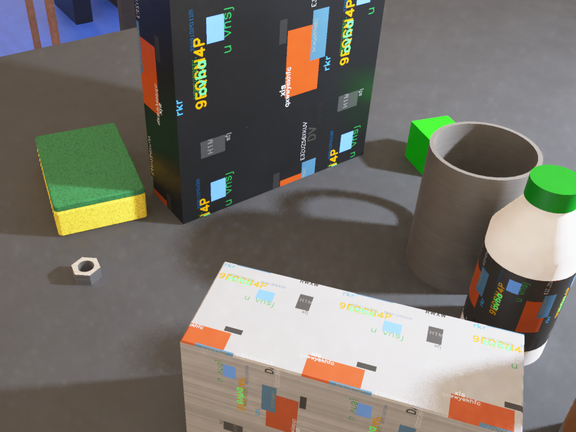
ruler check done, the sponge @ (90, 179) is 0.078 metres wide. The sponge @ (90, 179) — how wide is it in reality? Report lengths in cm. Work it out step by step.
Physical span = 7.8 cm (as stated)
Answer: 7.8 cm
